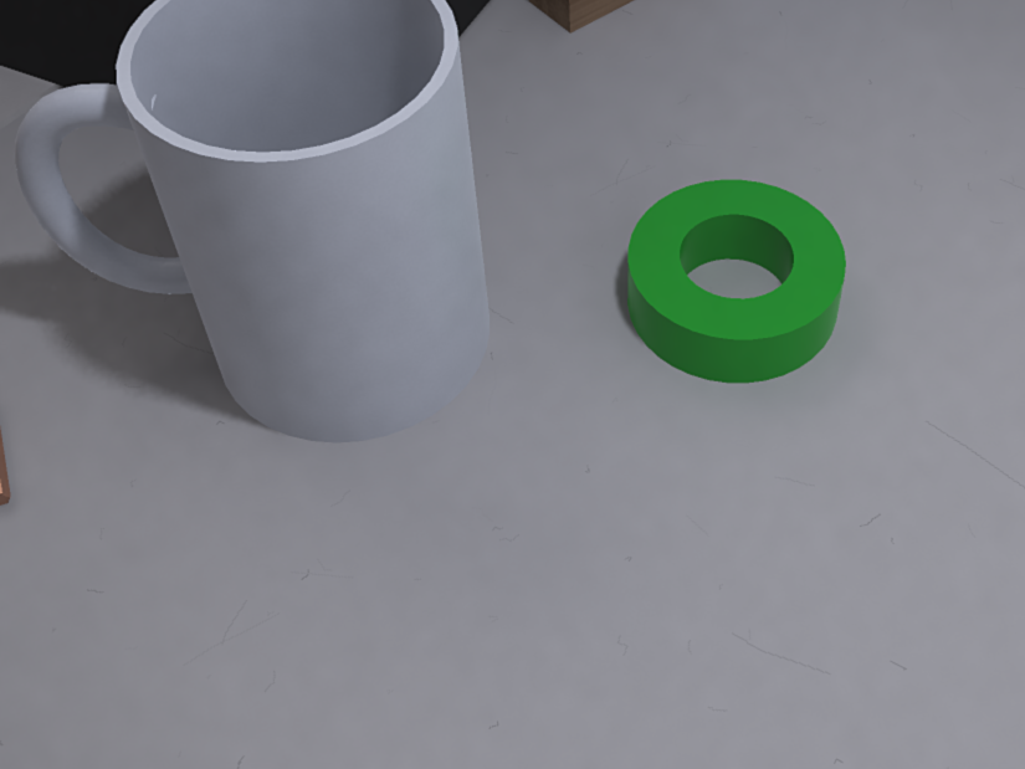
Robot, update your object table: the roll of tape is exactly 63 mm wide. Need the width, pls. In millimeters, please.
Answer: 63 mm
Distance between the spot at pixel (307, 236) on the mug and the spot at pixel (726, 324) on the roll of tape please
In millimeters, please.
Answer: 126 mm
